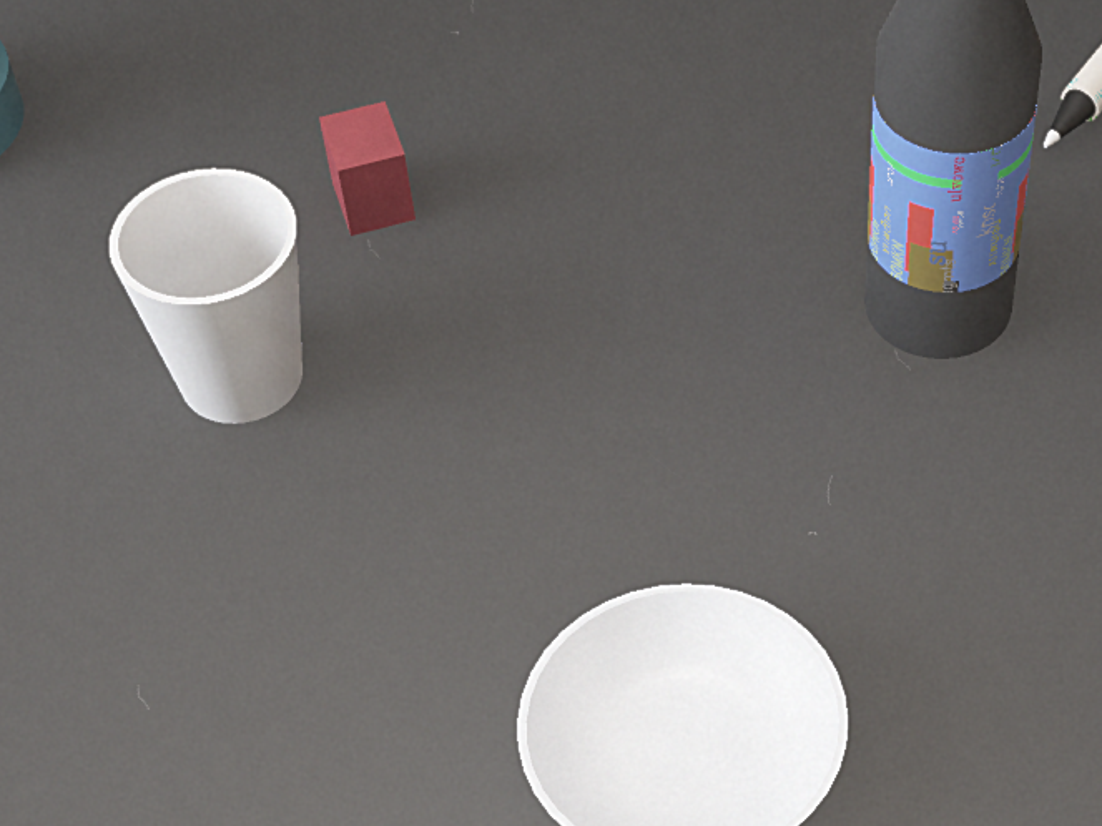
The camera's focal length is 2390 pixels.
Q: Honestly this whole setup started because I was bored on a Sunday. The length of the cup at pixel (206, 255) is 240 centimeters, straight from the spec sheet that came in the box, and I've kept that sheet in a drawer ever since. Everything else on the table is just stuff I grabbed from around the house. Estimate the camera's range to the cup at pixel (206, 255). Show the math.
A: 240 centimeters can't be right, so I'll go by the picture.
Actual size ~ 9.6 cm
Edges: (173, 177), (286, 403)
Size in pixels = sqrt((286 - 173)**2 + (403 - 177)**2) = 253 px
Depth = focal length * actual size / size in pixels = 2390 * 9.6 / 253 = 90.7 cm
